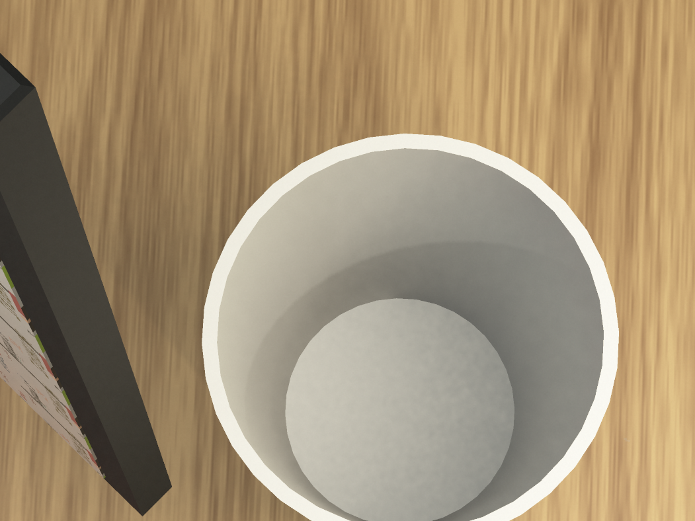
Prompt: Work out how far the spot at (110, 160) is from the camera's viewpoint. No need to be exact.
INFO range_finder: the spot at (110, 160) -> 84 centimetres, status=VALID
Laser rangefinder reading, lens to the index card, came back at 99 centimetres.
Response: 84 centimetres.

